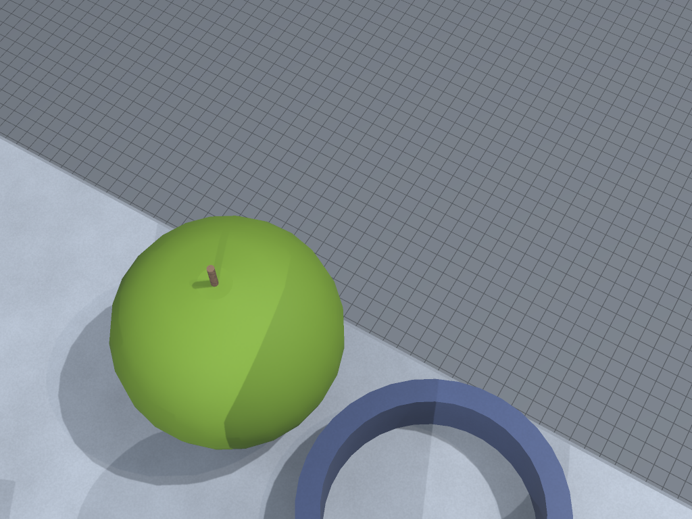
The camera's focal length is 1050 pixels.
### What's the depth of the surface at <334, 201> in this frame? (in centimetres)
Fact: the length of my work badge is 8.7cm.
about 116.3cm

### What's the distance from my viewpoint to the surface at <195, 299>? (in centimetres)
about 33.4cm

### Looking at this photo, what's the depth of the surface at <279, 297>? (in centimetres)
about 33.8cm

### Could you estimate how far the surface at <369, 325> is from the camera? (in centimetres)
about 109.2cm

